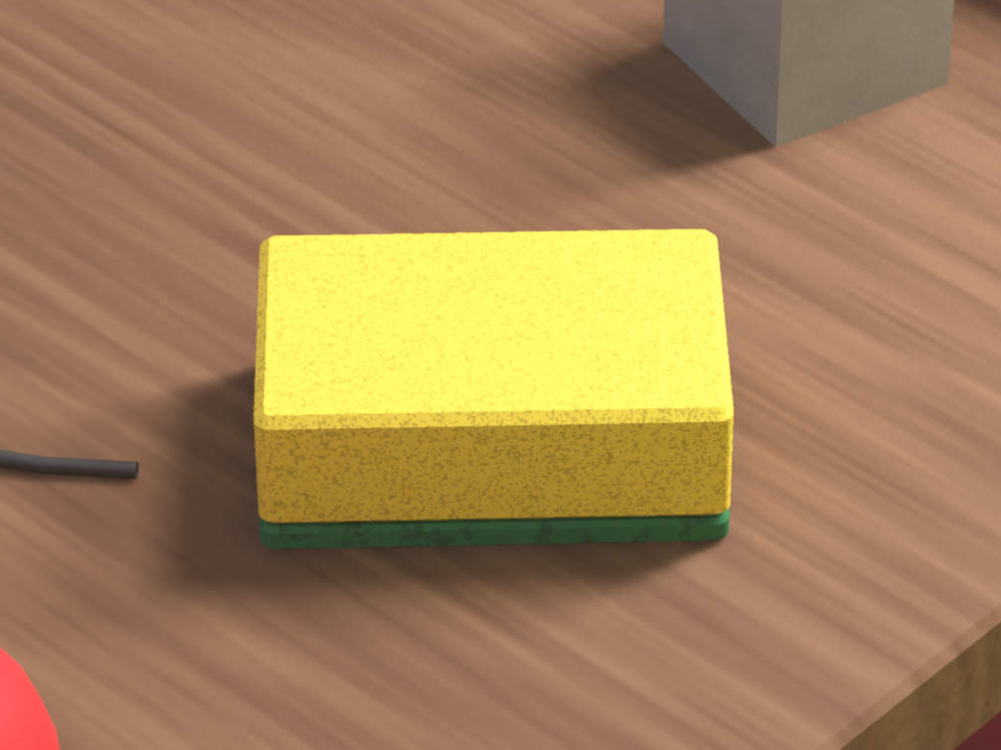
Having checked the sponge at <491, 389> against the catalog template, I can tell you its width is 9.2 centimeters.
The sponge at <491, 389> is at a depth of 84.8 centimeters.
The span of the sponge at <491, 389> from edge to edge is 9.2 centimeters.
